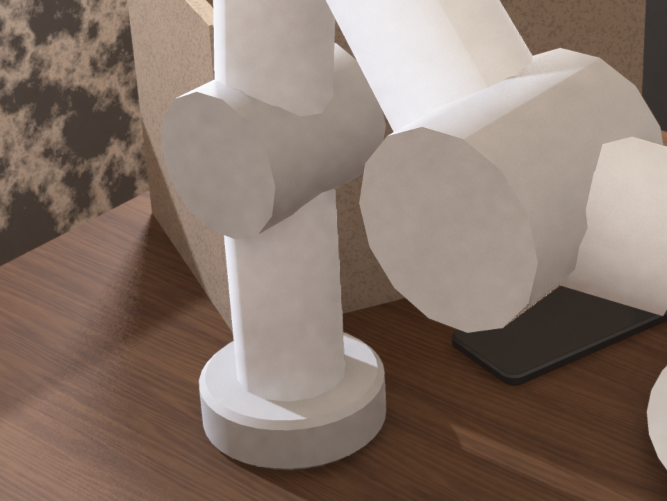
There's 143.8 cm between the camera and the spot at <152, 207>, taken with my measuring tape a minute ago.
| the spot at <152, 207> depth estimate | 143.8 cm |
